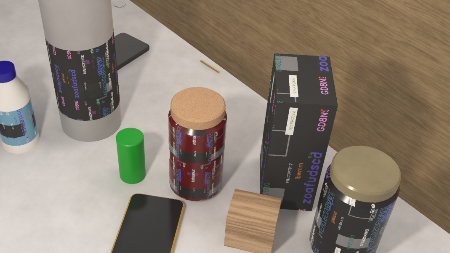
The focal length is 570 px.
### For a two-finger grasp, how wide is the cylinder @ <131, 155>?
approximately 1.3in

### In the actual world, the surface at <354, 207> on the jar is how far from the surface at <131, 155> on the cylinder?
approximately 11.1in

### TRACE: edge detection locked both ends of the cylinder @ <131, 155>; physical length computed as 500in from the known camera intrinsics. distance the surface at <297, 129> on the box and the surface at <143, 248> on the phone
approximately 8.9in

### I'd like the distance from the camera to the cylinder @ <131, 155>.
approximately 28.3in

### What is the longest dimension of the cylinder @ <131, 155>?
About 3in, going by the photo. Is 500in a typo?

